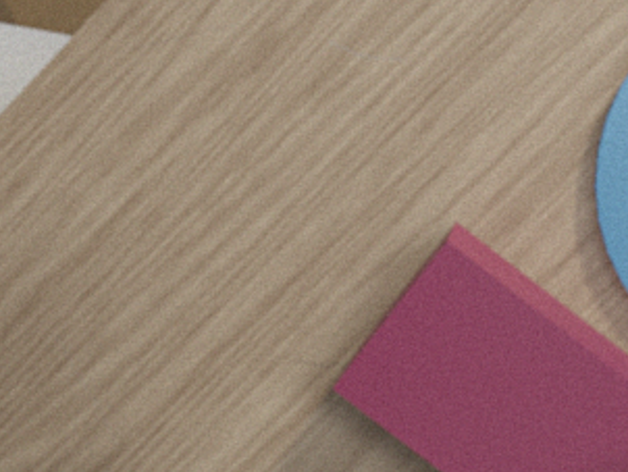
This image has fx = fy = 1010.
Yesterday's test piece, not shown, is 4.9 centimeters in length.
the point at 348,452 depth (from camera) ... 25.7 centimeters.
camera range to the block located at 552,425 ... 20.8 centimeters.
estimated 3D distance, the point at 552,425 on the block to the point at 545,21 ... 9.5 centimeters.
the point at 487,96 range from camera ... 24 centimeters.
